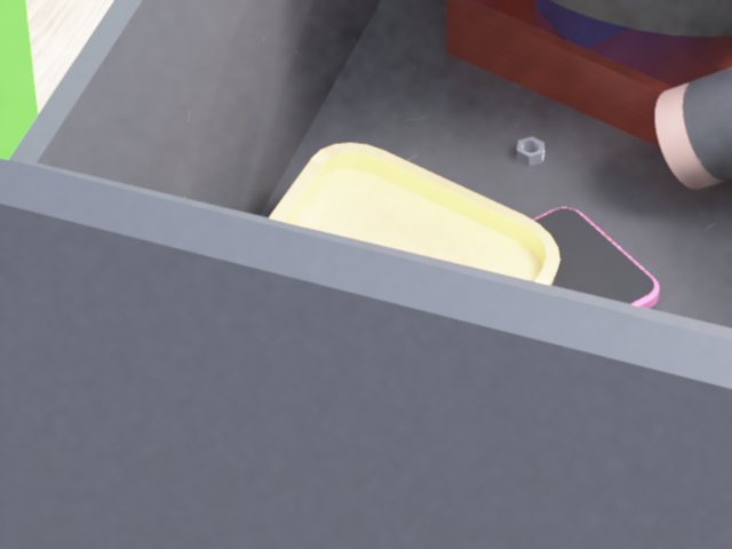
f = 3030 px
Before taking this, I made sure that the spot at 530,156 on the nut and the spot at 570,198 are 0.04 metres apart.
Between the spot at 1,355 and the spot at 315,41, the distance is 0.63 metres.
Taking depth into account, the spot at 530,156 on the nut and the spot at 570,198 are 0.04 metres apart.
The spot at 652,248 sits 1.88 metres from the camera.
